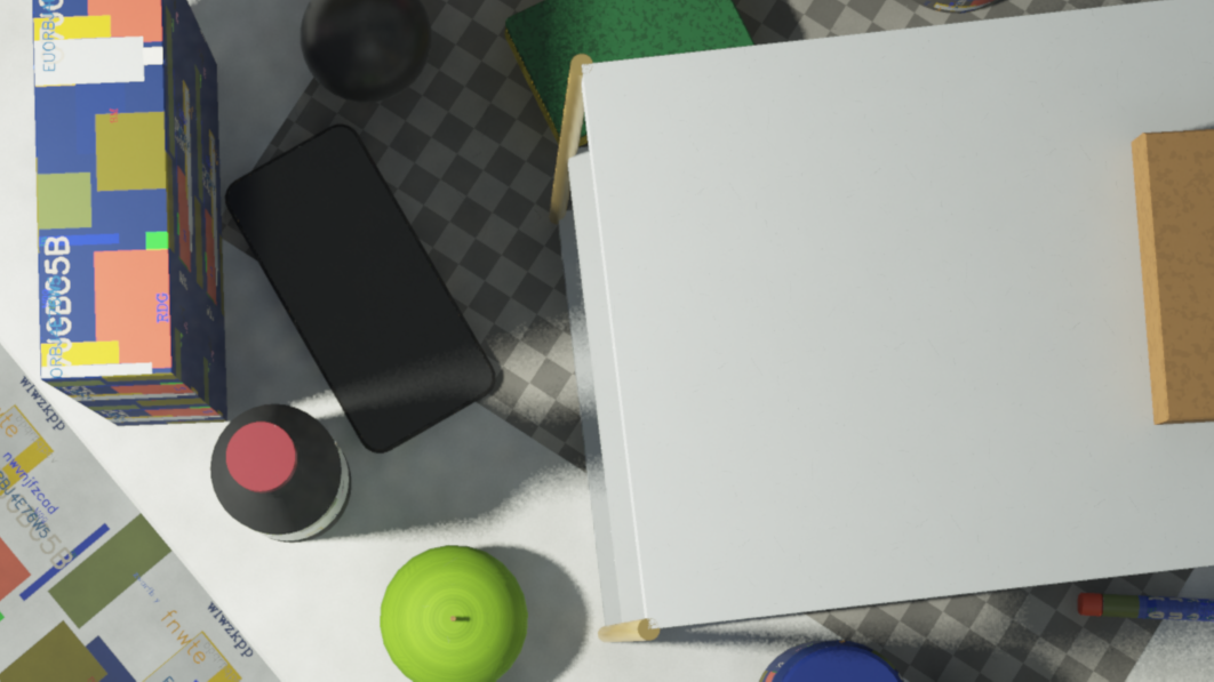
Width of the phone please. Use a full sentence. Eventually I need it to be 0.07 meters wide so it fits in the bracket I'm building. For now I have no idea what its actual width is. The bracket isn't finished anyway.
Edge to edge, the phone spans 0.08 meters.

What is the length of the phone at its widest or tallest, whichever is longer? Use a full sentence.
The span of the phone along its longest direction is 0.16 meters.

